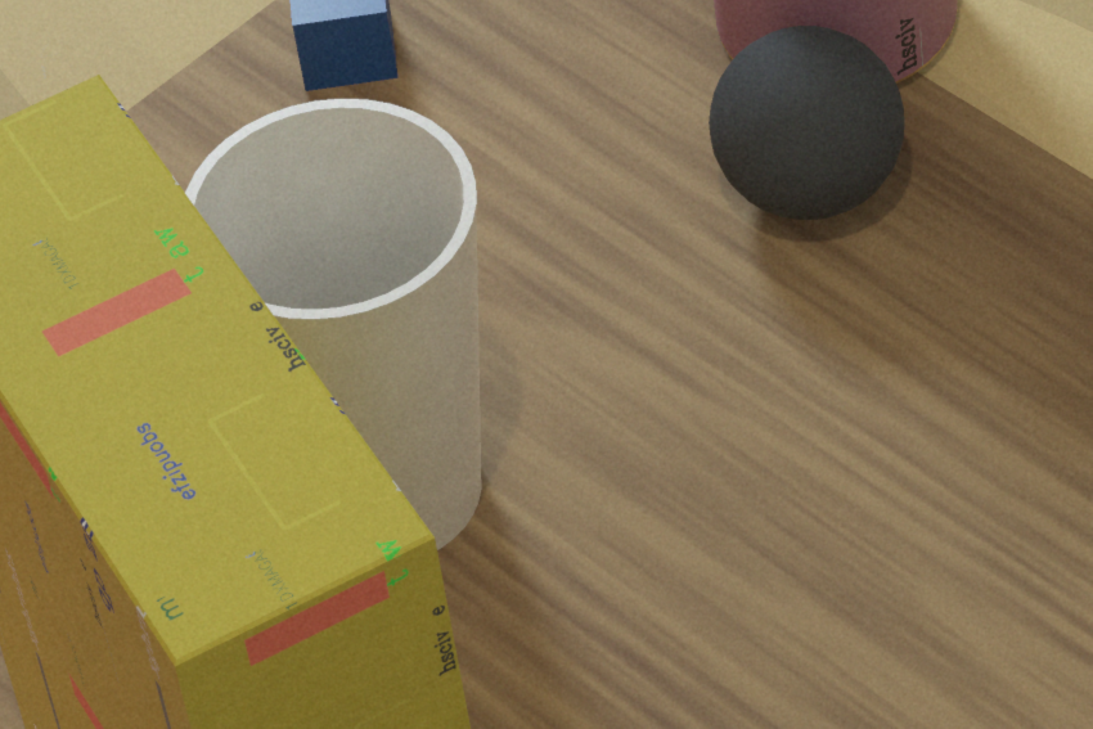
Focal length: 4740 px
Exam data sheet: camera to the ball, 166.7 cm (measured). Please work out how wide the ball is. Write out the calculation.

Depth ≈ 166.7 cm (given)
Endpoints: (721, 165), (892, 80)
Apparent span = sqrt((892 - 721)^2 + (165 - 80)^2) = 191 px
True span = depth * apparent span / focal length = 166.7 * 191 / 4740 = 6.7 cm
